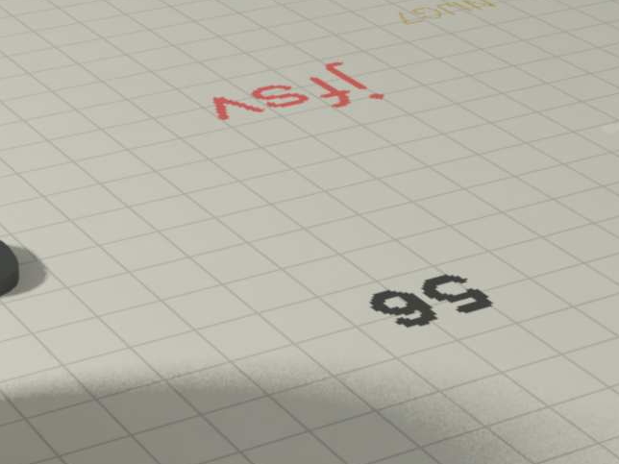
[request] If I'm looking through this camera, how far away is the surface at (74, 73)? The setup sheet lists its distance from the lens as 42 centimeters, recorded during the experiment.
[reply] 42 centimeters
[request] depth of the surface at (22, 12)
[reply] About 45.5 centimeters
